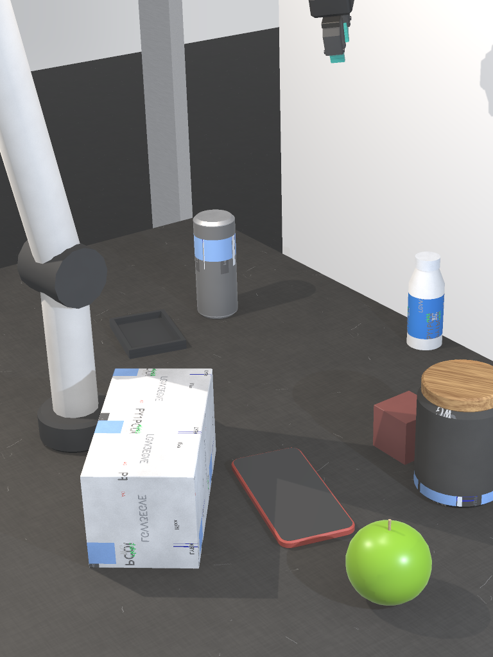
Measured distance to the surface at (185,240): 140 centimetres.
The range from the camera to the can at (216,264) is 118.1 centimetres.
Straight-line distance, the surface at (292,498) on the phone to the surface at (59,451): 20.4 centimetres.
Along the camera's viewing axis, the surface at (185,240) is 140 centimetres out.
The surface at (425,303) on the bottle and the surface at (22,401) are 37.1 centimetres apart.
